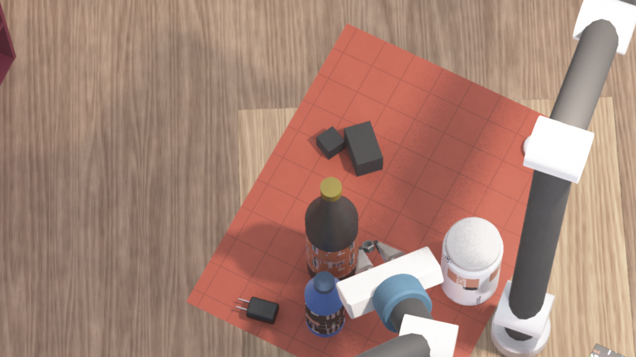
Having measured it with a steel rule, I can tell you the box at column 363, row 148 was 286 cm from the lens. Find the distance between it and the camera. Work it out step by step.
Distance from the camera = 286.0 cm (given)
Answer: 286.0 cm
